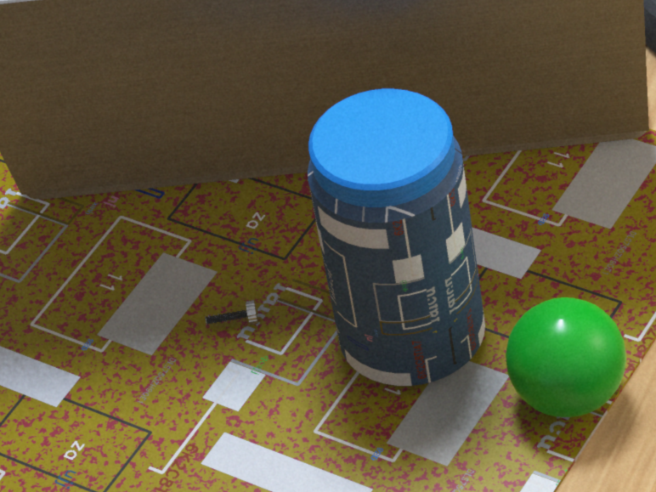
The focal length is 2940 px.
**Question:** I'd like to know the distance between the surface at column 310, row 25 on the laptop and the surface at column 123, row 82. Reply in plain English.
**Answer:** About 10 centimetres, straight-line.

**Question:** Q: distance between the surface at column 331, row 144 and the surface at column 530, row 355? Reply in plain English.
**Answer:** About 14 centimetres apart.

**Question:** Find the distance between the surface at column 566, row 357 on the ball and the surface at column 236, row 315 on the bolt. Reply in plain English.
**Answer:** They're about 19 centimetres apart.

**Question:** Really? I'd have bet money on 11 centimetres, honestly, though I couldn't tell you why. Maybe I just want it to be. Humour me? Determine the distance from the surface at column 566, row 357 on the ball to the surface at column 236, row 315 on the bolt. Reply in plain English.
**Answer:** About 19 centimetres.

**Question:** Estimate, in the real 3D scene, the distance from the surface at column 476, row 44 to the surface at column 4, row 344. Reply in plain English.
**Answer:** ~28 centimetres

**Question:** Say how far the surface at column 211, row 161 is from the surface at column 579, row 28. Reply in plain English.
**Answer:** Close to 22 centimetres.

